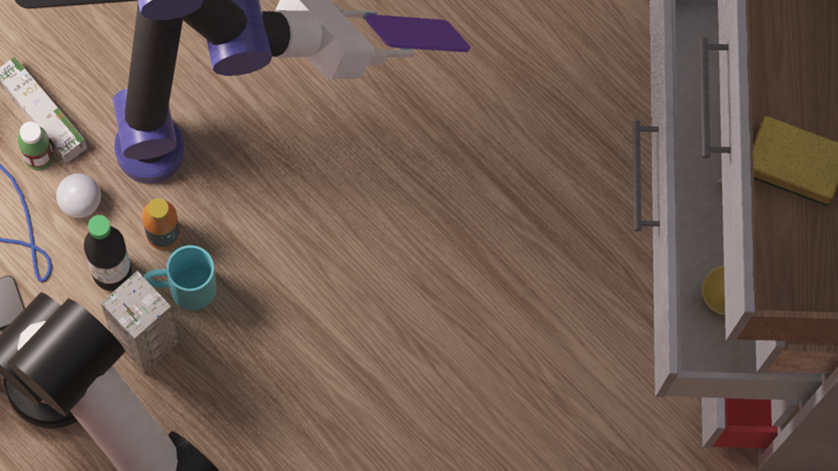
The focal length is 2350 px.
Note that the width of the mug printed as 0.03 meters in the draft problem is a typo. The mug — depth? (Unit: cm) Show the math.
True size ≈ 8.9 cm
Edges: (169, 258), (211, 300)
Apparent size = √((211 - 169)² + (300 - 258)²) = 59 px
Distance = focal length × true size / apparent size = 2350 × 8.9 / 59 = 354.5 cm
